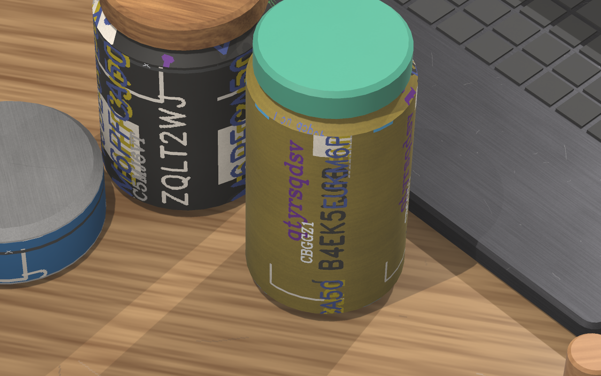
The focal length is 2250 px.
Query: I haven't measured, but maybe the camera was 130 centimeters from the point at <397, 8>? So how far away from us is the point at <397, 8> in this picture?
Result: 108 centimeters
